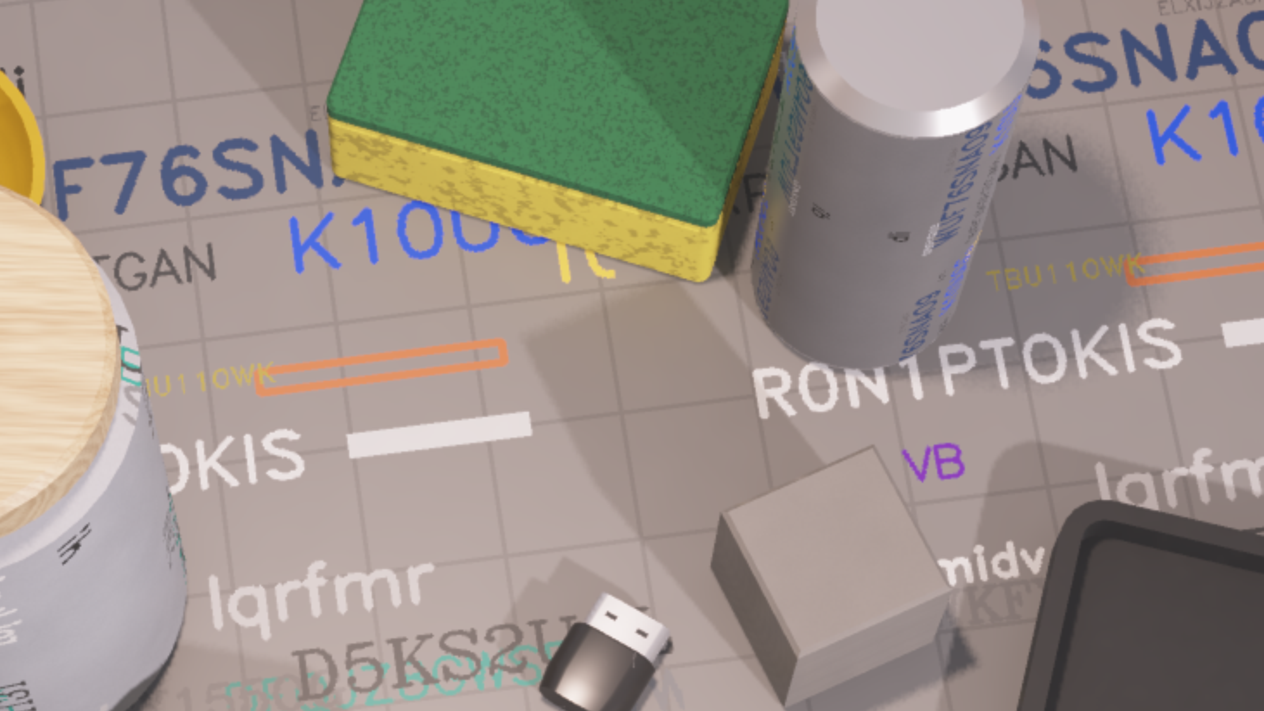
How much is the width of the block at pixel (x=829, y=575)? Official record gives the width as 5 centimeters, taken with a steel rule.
5 centimeters
